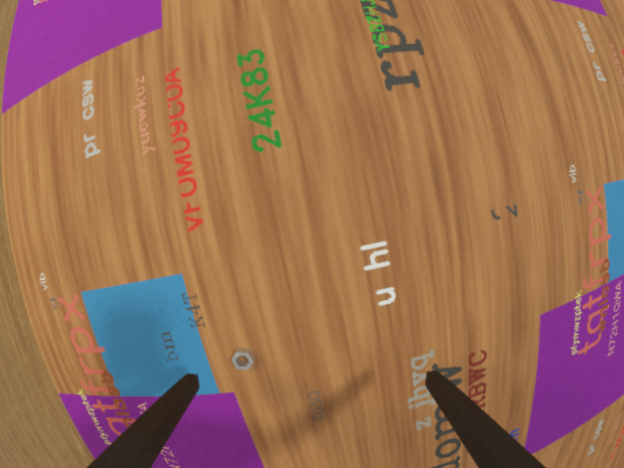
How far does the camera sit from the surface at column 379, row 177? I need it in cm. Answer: 14.1 centimeters
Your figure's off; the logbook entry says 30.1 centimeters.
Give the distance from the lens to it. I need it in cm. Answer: 30.1 centimeters
